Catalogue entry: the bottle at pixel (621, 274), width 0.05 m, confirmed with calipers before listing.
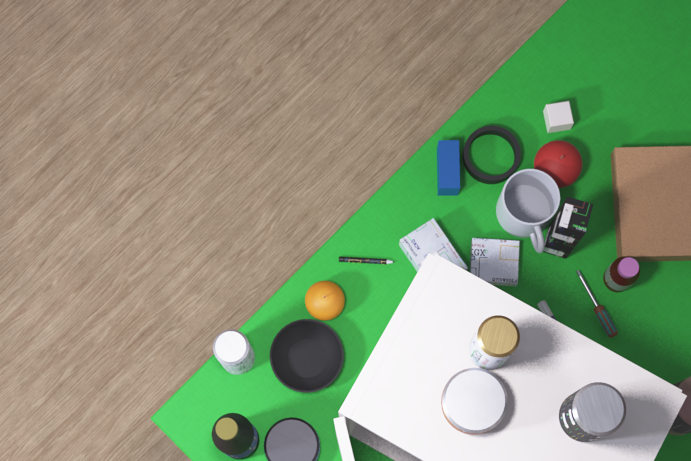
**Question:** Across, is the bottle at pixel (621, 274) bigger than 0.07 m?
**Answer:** No.

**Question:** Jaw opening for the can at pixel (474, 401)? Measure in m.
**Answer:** ~0.1 m.

